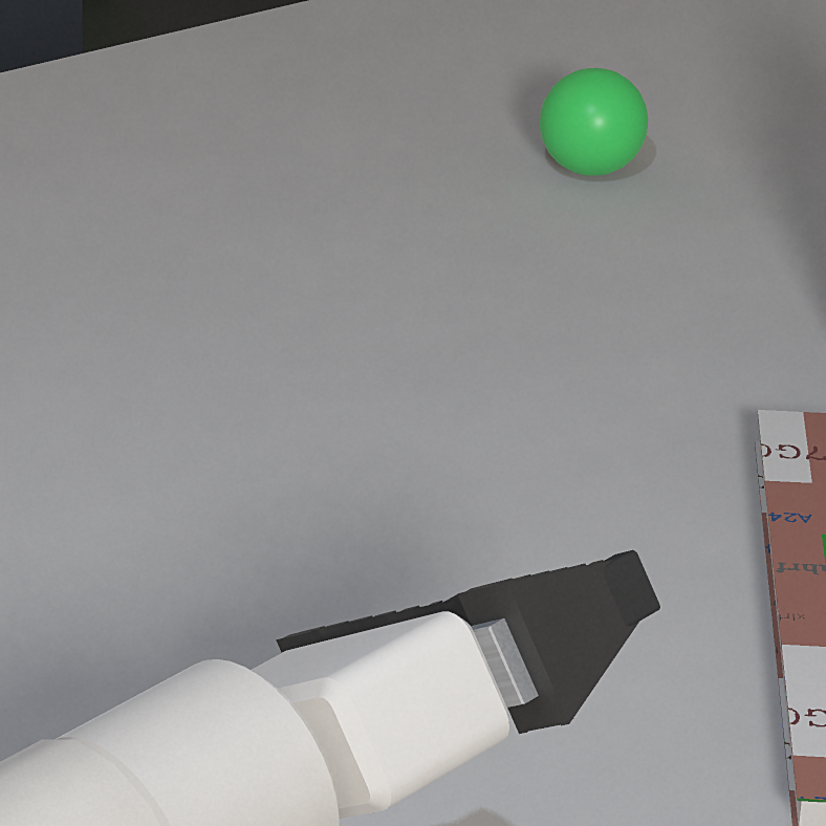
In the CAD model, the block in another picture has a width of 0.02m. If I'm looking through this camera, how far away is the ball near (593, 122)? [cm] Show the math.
True span ≈ 4.2 cm
Edges: (540, 122), (647, 122)
Span in pixels = 647 − 540 = 107 px
Focal length ≈ 3640 px
Distance = focal length × true span ÷ span in pixels = 3640 × 4.2 ÷ 107 = 142.9 cm
